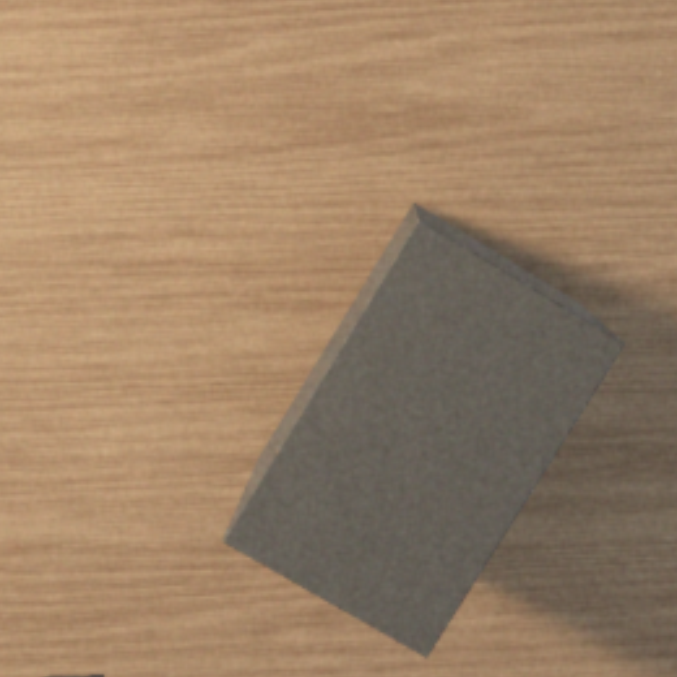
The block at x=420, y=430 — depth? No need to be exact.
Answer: Around 24cm.
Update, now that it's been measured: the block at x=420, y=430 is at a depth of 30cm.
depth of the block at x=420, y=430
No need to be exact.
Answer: 30cm.
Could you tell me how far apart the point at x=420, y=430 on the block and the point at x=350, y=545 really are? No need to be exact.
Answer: Around 4cm.
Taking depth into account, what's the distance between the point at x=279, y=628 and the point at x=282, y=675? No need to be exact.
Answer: Around 2cm.
